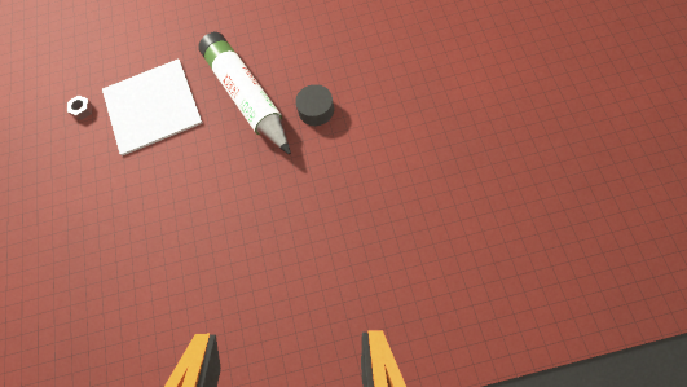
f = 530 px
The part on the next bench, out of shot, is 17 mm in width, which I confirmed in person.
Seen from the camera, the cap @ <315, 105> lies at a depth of 317 mm.
